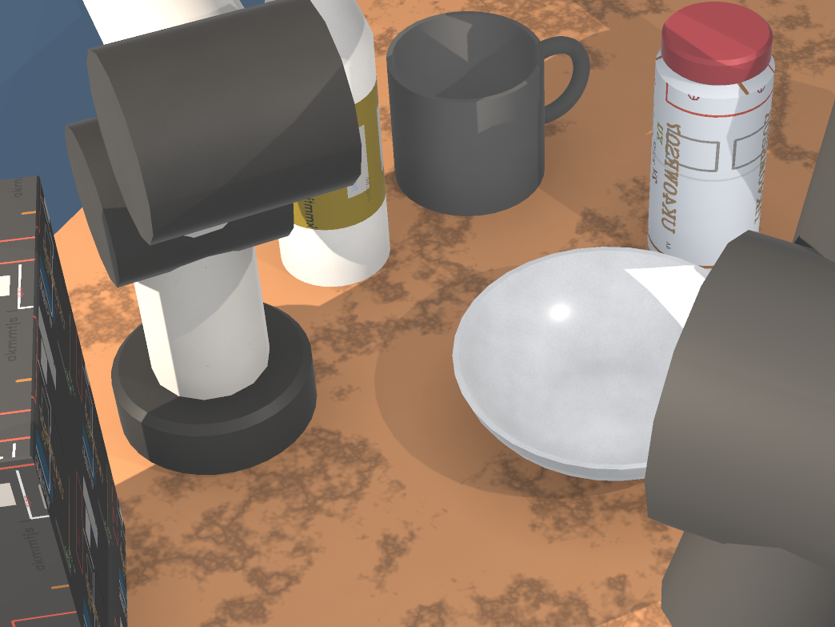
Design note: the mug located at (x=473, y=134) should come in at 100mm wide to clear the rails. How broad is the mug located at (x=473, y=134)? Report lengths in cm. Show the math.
Depth ≈ 101.1 cm
Opposite edges: (389, 88), (544, 137)
Span in the image = √((544 − 389)² + (137 − 88)²) = 163 px
Focal length ≈ 1830 px
Actual span = depth × span in the image / focal length = 101.1 × 163 / 1830 = 9.0 cm
